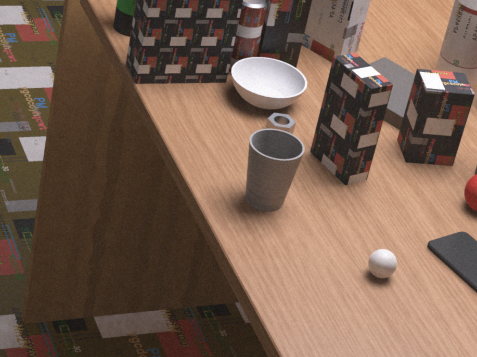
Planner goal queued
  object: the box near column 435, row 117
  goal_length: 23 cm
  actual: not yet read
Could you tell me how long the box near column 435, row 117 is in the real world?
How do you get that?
Depth ~ 235.6 cm
Endpoints: (422, 163), (448, 71)
Size in pixels = sqrt((448 - 422)**2 + (163 - 71)**2) = 96 px
Focal length ~ 1530 px
True size = depth * size in pixels / focal length = 235.6 * 96 / 1530 = 14.8 cm
